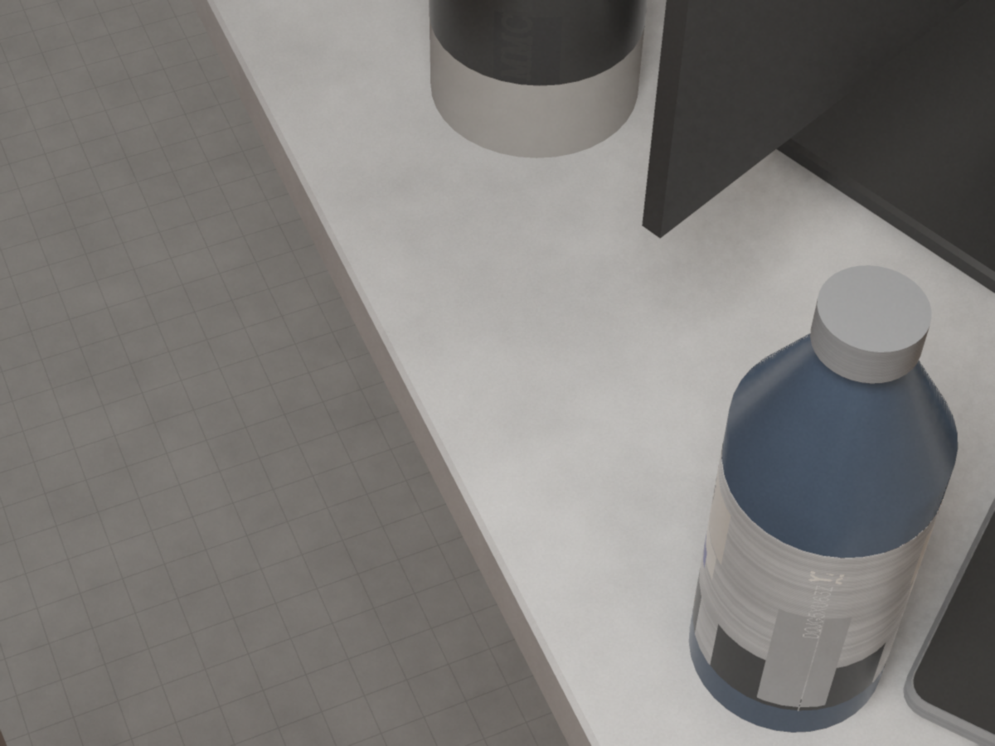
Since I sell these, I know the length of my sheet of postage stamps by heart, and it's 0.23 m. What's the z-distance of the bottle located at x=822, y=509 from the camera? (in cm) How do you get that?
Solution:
Actual size ≈ 6.3 cm
Edge pixels: (719, 462), (930, 533)
Apparent size = √((930 - 719)² + (533 - 462)²) = 223 px
Focal length ≈ 1900 px
Depth = focal length · actual size / apparent size = 1900 · 6.3 / 223 = 53.7 cm
